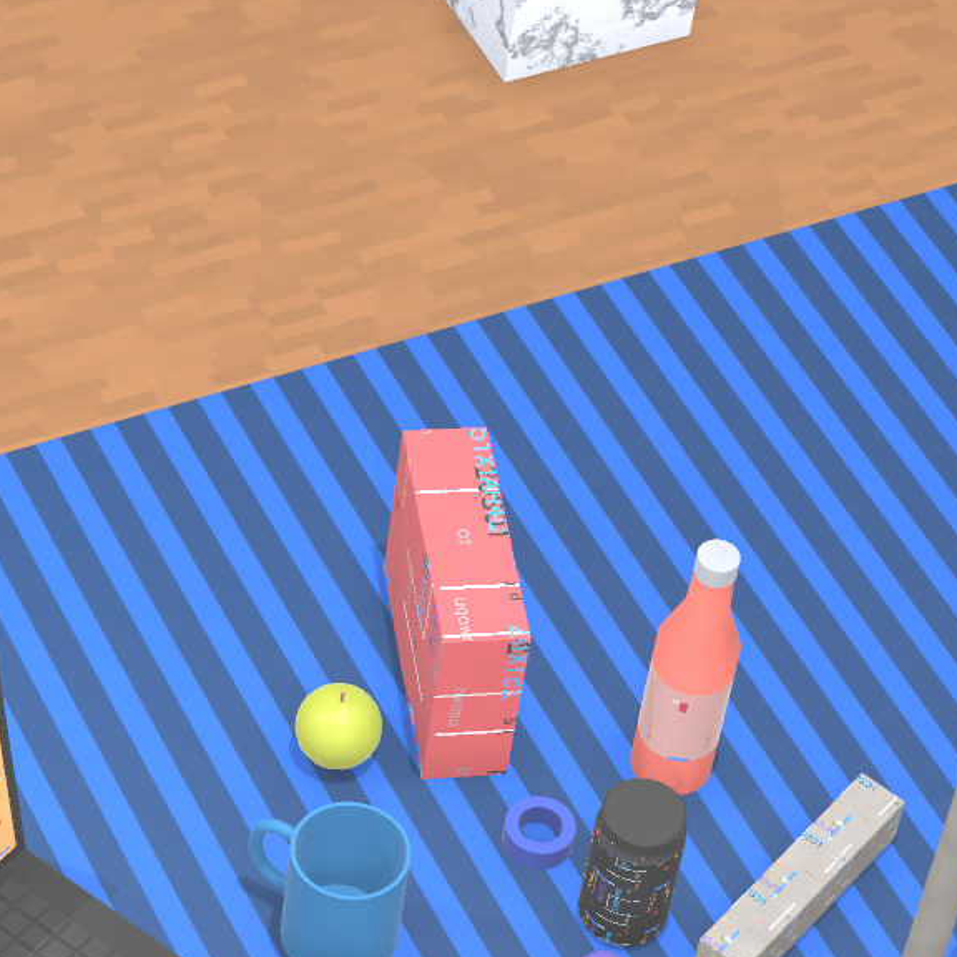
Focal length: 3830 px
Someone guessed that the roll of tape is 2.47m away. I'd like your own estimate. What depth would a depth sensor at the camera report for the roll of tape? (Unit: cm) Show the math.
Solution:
Actual size ≈ 5.1 cm
Opposite edges: (504, 826), (574, 840)
Size in the image = √((574 − 504)² + (840 − 826)²) = 71 px
Distance = focal length × actual size / size in the image = 3830 × 5.1 / 71 = 275.1 cm
